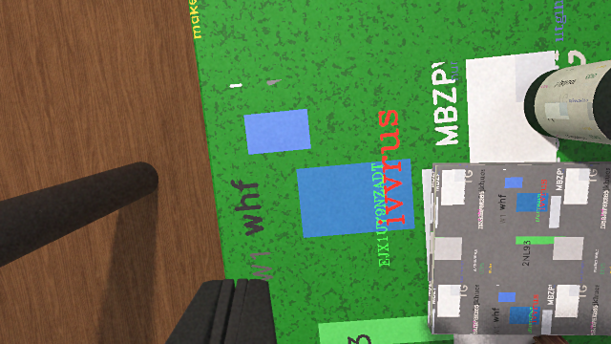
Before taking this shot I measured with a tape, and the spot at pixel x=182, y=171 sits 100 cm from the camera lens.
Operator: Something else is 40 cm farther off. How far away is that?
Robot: 140 cm
